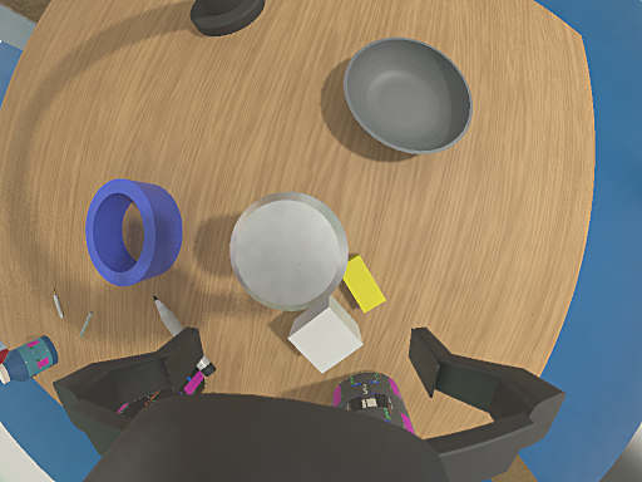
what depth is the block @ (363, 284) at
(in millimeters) 231
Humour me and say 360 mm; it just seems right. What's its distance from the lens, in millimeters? 231
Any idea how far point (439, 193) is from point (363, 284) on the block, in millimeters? 113
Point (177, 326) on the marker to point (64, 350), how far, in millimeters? 291
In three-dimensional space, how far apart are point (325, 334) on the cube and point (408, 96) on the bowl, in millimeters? 232
